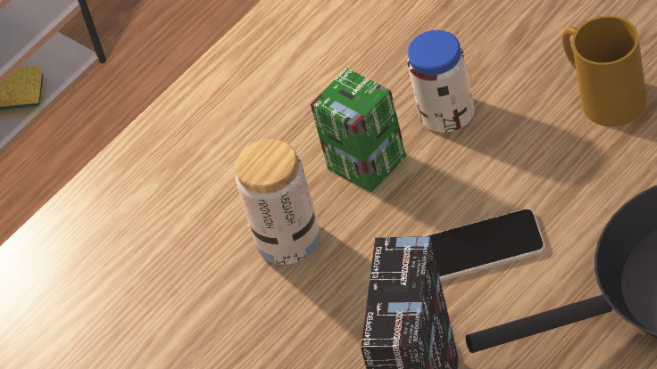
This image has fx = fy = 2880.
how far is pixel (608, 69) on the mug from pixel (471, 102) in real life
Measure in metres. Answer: 0.19 metres
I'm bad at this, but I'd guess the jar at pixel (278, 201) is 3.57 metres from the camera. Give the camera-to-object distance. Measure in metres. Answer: 3.33 metres
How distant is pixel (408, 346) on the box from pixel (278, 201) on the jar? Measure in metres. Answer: 0.37 metres
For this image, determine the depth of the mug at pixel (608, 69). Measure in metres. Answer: 3.39 metres
